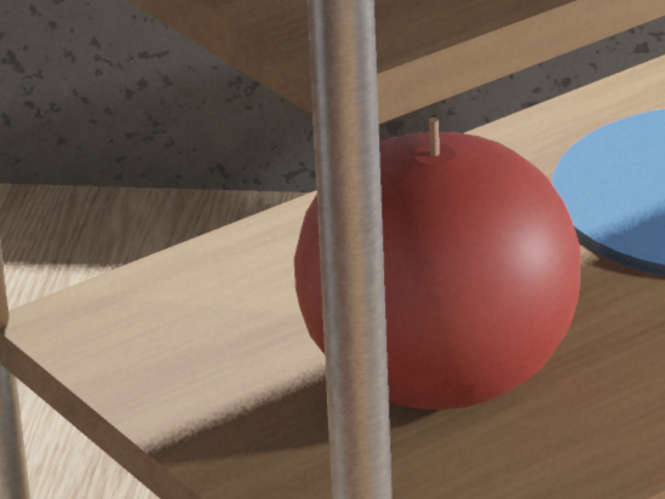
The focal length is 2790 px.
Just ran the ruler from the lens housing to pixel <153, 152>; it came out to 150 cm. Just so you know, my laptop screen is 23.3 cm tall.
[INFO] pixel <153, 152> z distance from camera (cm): 150
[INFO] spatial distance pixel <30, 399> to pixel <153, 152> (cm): 21
